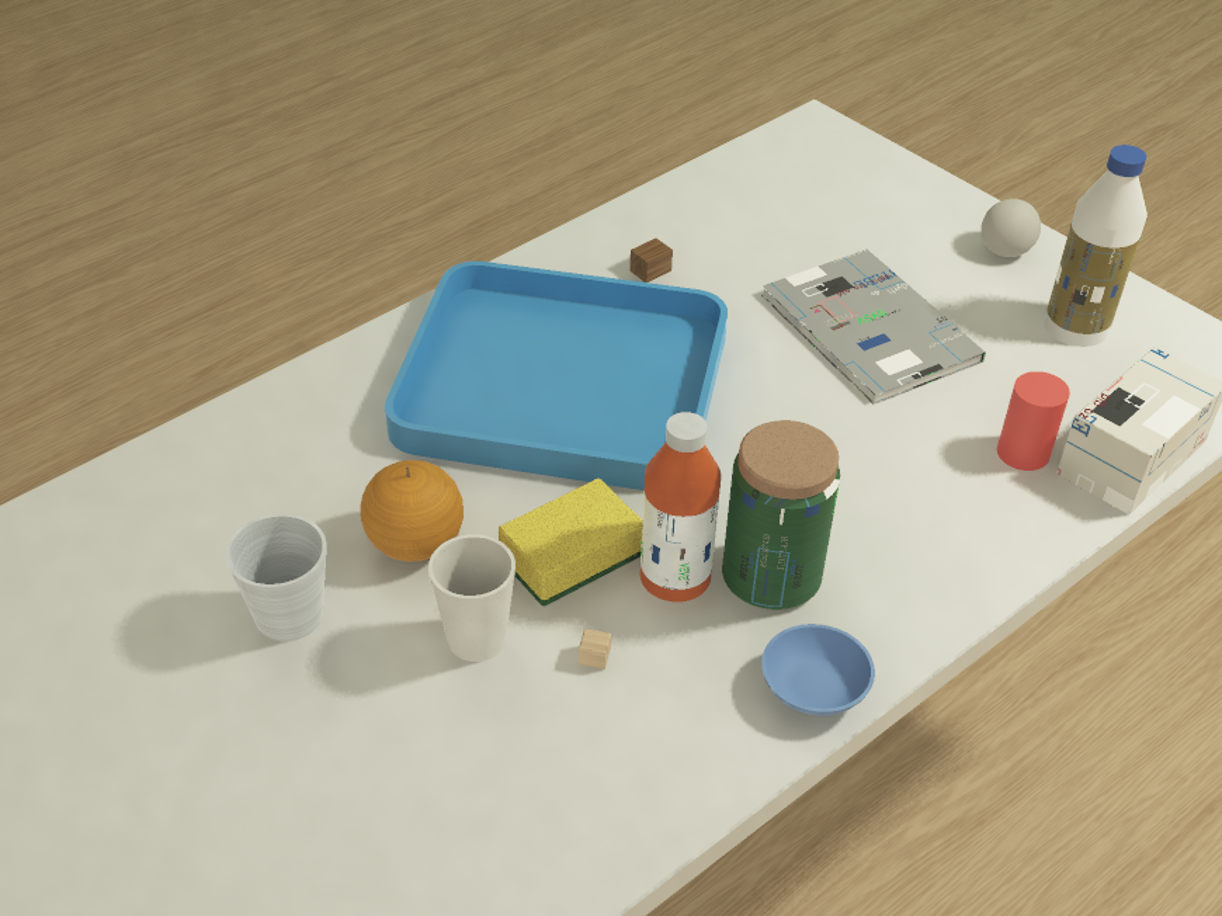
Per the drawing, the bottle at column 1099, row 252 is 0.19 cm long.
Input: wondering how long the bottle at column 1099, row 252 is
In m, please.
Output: That 0.19 cm doesn't fit this picture. I'd estimate 0.19 m.
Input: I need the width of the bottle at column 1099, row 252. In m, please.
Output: Approx. 0.06 m
